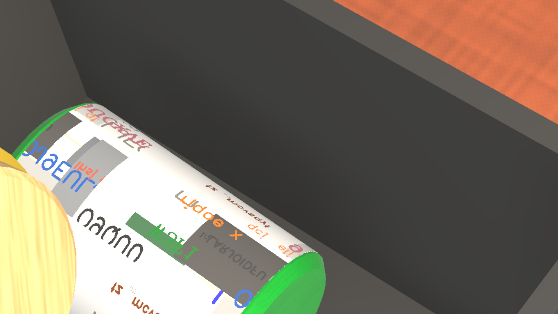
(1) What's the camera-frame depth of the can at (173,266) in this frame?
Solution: Maybe 62.3 centimeters.
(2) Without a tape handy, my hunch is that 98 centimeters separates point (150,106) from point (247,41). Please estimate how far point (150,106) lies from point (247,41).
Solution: Around 11.8 centimeters.
